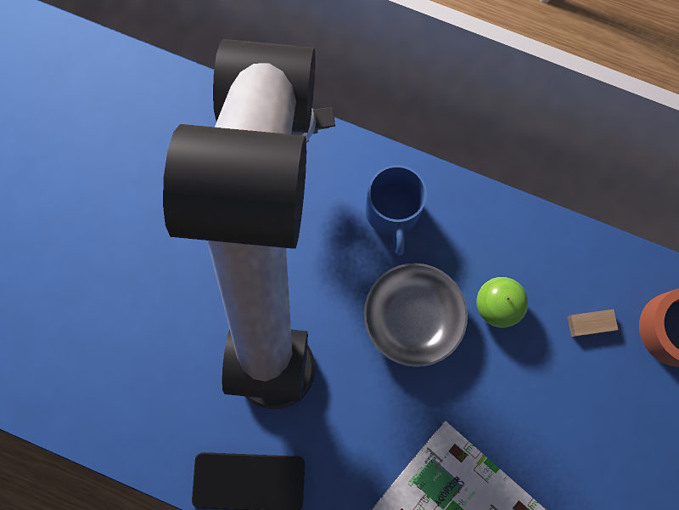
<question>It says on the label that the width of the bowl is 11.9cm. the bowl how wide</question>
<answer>11.9cm</answer>
